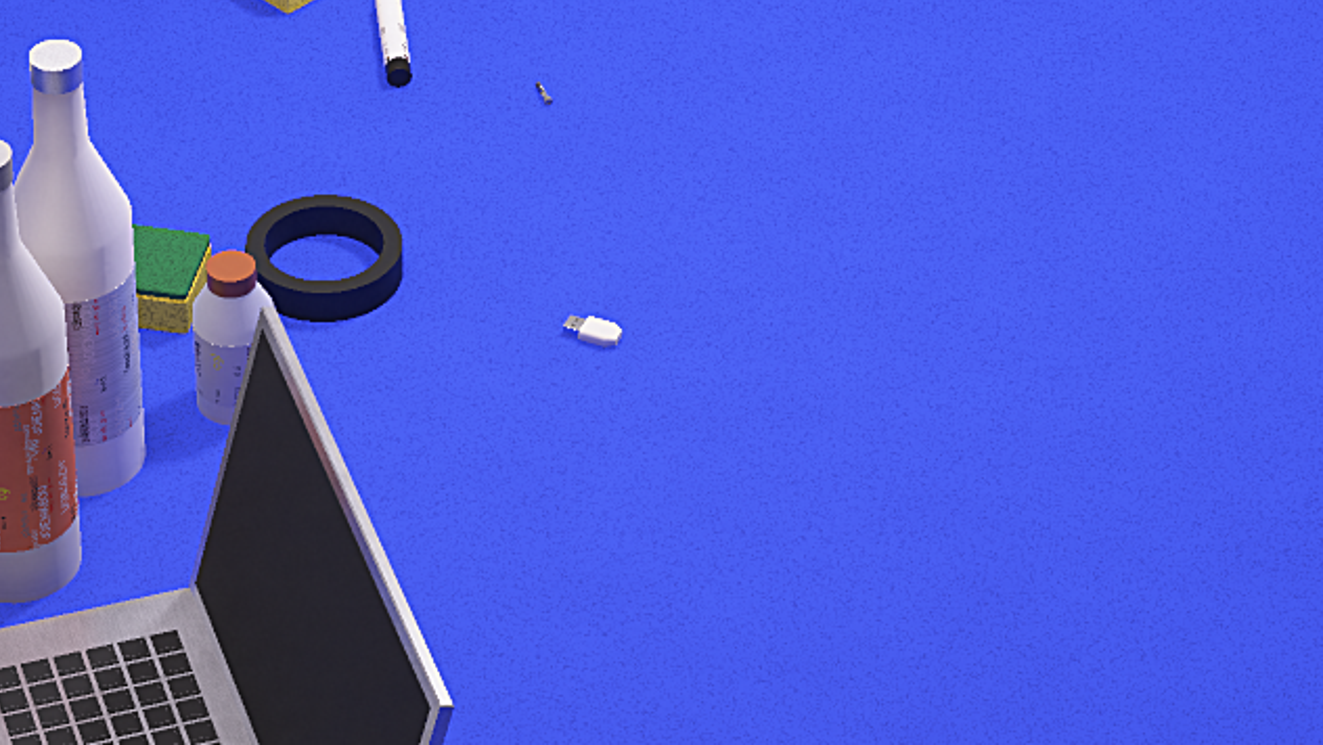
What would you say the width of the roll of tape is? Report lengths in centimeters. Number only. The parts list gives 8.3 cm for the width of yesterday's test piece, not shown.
9
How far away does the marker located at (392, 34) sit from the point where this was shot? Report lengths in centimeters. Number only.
311
